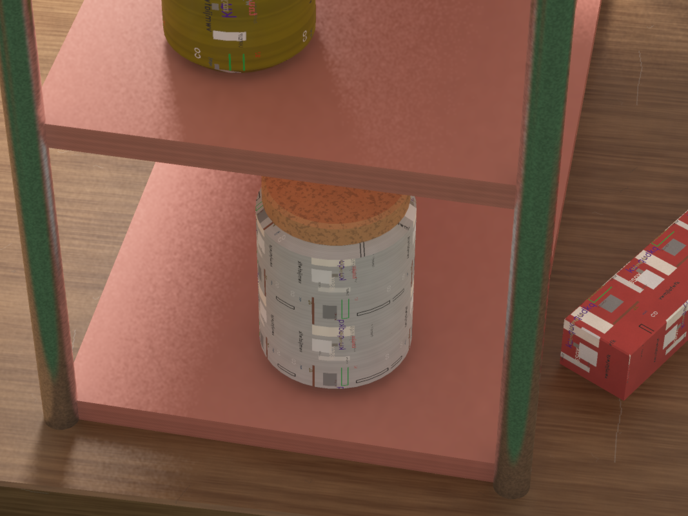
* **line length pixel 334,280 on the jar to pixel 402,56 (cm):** 12.2
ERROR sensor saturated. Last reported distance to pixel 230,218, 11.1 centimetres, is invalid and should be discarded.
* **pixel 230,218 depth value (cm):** 126.8
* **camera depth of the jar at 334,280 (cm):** 110.4
